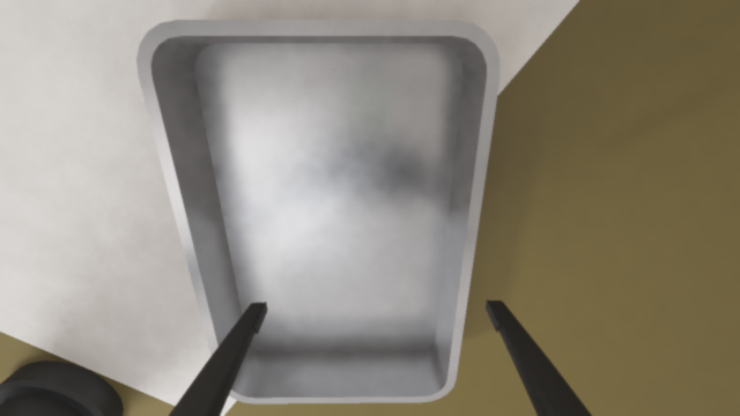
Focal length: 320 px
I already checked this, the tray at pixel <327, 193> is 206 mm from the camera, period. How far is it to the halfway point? 103 mm
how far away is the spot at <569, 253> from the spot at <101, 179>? Approx. 318 mm
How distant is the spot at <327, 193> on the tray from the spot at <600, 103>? Approx. 172 mm
